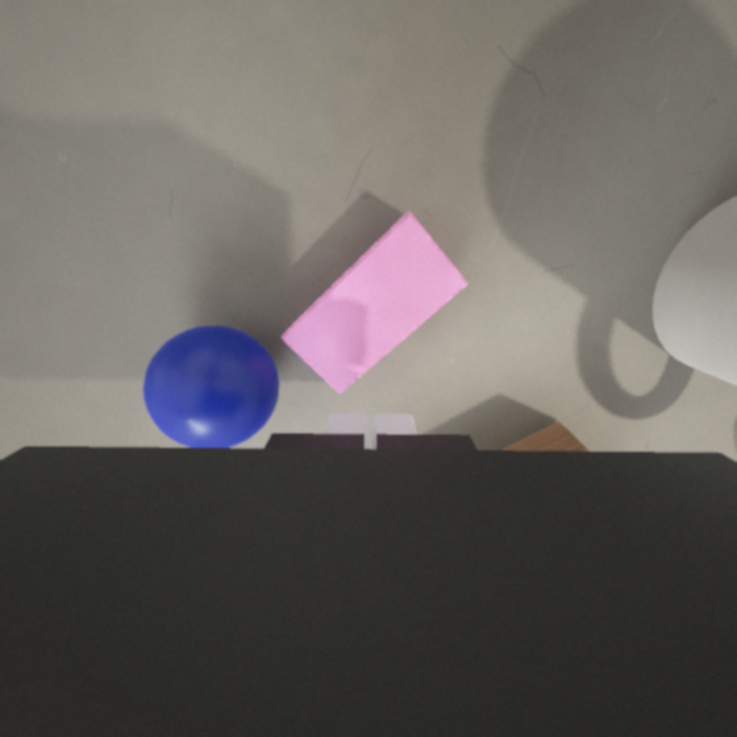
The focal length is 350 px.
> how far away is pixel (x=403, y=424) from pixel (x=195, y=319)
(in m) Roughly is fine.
0.09 m
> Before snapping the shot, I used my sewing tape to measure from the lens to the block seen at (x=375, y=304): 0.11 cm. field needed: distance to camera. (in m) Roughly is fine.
It looks closer to 0.11 m, so I'd double-check that 0.11 cm.
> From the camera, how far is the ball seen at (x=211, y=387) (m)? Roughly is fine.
0.1 m
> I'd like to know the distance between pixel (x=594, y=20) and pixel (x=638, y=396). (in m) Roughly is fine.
0.13 m
